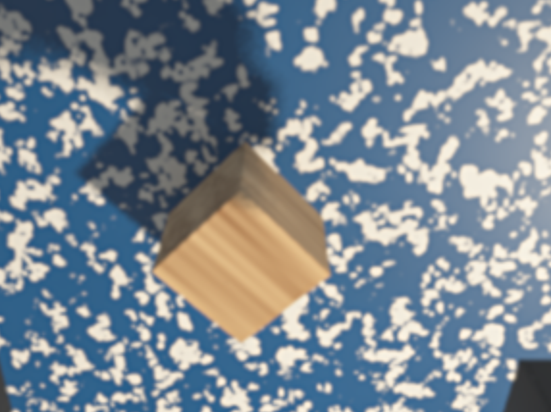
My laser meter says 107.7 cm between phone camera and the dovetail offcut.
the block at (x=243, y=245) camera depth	15.5 cm
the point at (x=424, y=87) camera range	17.1 cm
